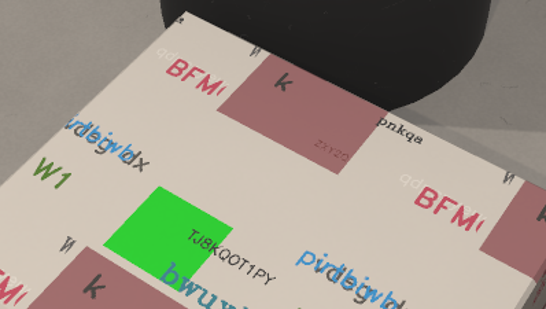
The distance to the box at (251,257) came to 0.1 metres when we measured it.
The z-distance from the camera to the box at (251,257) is 0.1 metres.
